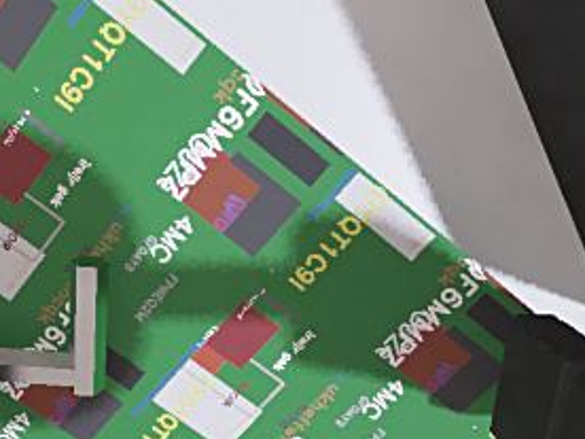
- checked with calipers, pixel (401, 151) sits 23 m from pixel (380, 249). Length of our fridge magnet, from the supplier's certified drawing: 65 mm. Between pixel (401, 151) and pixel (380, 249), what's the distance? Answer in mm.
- I think there's been a mix-up: it looks like 23 mm, not 23 m.
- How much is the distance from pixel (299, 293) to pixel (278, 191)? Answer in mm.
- 20 mm
